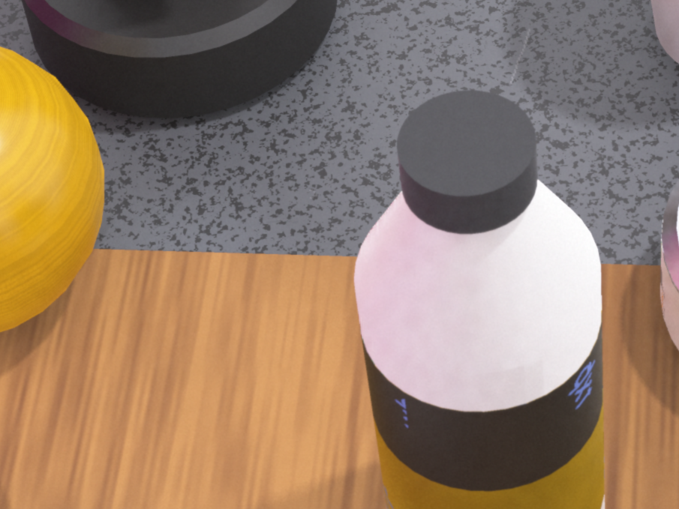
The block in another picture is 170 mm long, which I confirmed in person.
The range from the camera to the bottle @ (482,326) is 540 mm.
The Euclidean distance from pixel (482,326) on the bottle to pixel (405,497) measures 79 mm.
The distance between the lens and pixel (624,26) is 749 mm.
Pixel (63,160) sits 657 mm from the camera.
